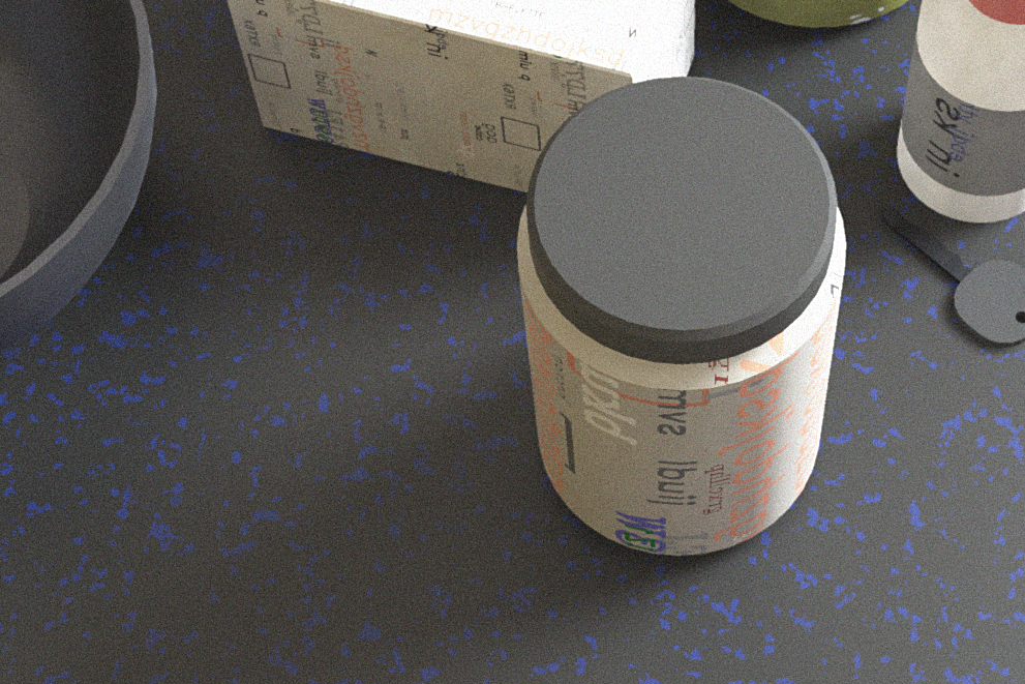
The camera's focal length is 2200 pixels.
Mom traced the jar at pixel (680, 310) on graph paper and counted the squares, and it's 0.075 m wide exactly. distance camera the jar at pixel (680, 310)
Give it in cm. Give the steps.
True span = 7.5 cm (your figure)
Endpoints: (524, 316), (837, 316)
Apparent span = 837 − 524 = 313 px
Depth = focal length × true span / apparent span = 2200 × 7.5 / 313 = 52.7 cm
